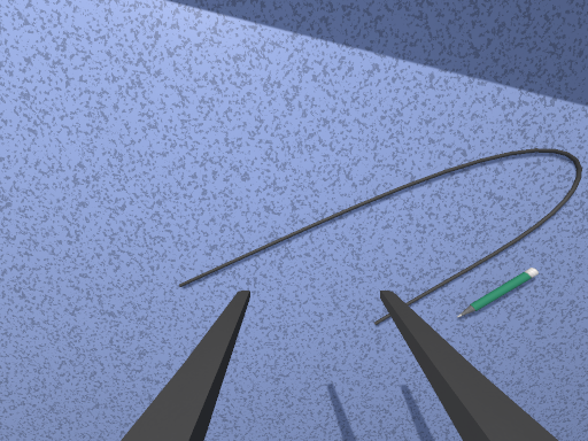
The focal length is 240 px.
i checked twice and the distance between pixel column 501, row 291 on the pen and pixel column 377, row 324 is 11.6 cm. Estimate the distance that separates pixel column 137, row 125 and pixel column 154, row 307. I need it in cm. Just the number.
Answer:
16
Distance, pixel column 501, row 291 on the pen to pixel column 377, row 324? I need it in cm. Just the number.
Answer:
11.6
